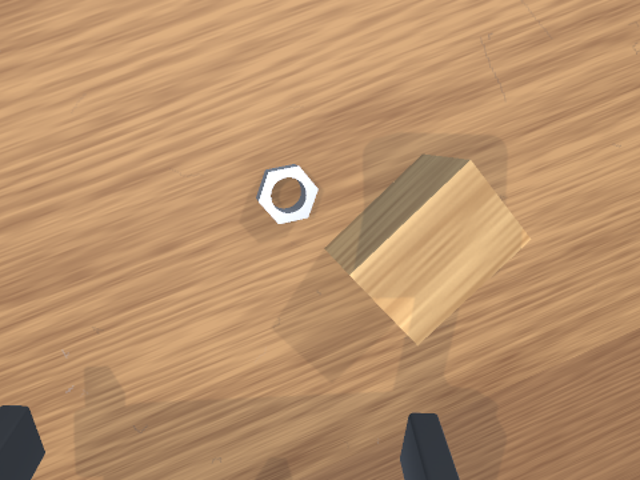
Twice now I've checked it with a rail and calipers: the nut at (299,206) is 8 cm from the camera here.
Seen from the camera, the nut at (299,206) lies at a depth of 8 cm.
